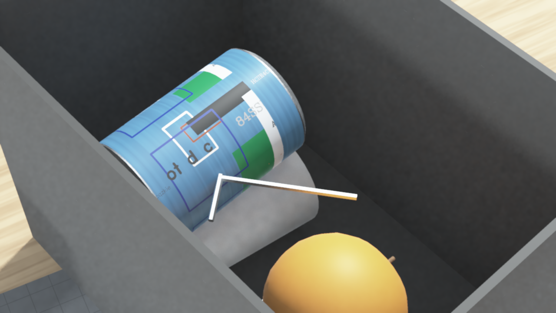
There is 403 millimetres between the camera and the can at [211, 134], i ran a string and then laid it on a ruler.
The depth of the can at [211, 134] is 403 millimetres.
